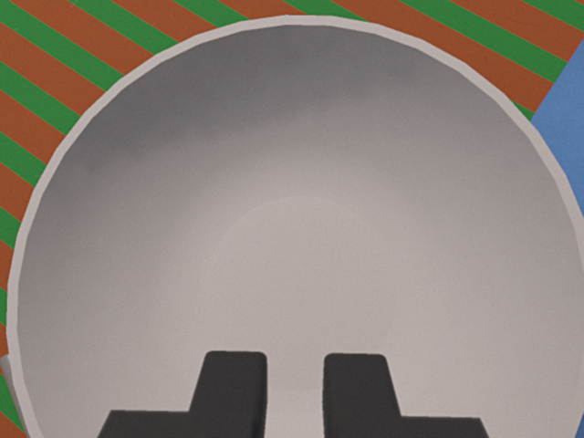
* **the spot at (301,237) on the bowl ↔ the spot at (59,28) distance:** 13.4 cm
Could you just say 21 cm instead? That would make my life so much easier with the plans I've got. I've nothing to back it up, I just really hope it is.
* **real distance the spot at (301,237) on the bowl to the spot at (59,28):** 13.4 cm
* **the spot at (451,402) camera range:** 14.1 cm
